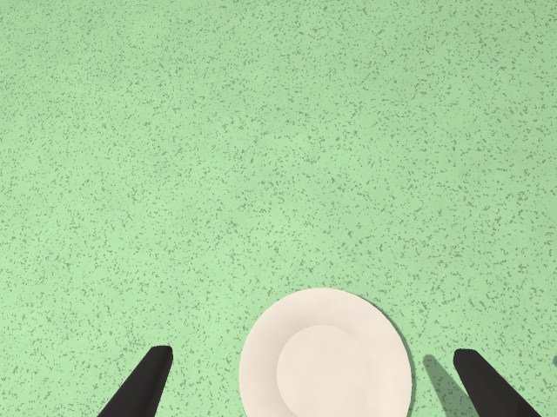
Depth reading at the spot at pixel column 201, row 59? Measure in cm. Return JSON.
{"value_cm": 56}
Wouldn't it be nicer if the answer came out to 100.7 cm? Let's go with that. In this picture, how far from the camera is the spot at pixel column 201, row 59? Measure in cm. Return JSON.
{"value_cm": 56}
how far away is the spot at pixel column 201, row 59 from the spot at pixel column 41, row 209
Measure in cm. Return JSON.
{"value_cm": 27.8}
